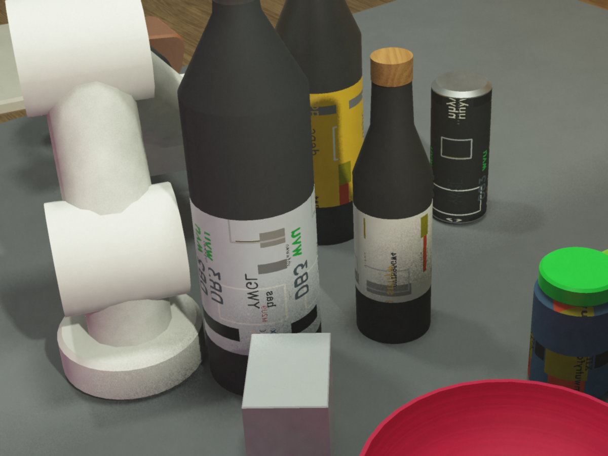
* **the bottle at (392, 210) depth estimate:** 31.4in
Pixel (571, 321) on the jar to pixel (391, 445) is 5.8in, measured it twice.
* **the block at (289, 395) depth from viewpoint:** 25.9in
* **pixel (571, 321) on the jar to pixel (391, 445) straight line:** 5.8in
